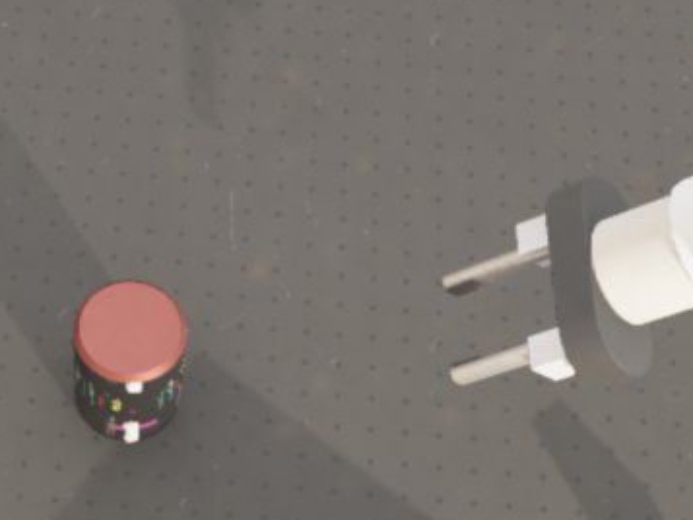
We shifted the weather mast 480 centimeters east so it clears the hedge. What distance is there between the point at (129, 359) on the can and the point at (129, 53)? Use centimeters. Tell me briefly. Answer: Looks like 33.1 cm.
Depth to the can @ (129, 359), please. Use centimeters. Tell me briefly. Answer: 110.8 cm from the camera.
